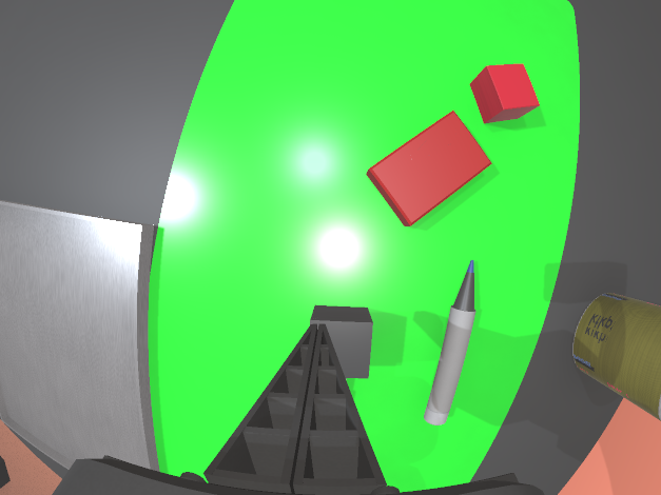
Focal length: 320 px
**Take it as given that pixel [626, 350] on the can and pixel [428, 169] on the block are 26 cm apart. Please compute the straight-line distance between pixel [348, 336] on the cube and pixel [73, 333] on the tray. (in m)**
about 0.341 meters

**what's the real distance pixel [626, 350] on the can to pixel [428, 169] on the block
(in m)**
0.26 meters

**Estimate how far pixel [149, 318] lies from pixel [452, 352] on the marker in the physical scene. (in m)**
about 0.306 meters

